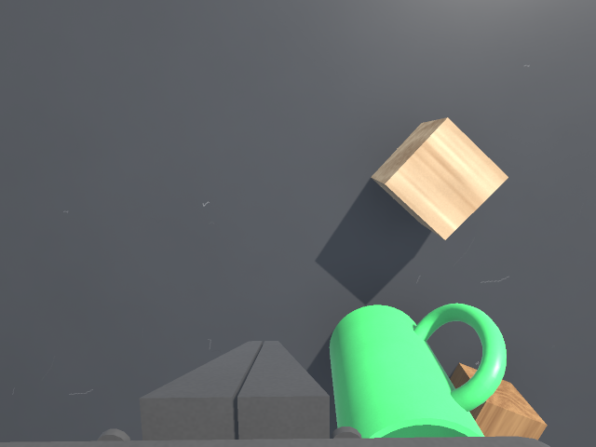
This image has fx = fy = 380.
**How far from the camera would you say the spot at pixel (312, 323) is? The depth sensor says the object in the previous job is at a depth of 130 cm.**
26.2 cm.

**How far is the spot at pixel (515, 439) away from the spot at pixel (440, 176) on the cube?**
16.2 cm.

